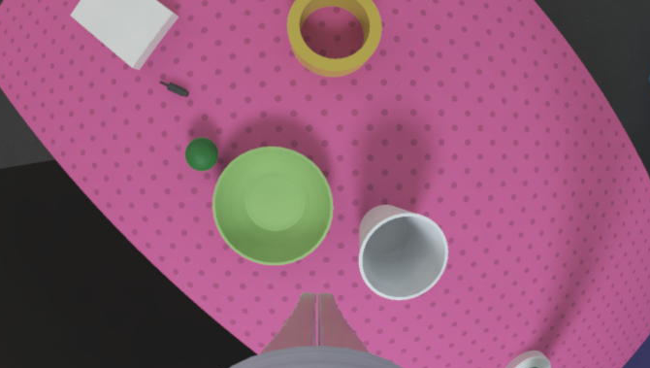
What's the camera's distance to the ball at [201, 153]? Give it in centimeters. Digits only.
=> 40.2
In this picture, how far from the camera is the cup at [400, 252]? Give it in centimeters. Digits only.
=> 45
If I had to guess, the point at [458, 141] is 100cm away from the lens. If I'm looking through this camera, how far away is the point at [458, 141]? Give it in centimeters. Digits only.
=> 45
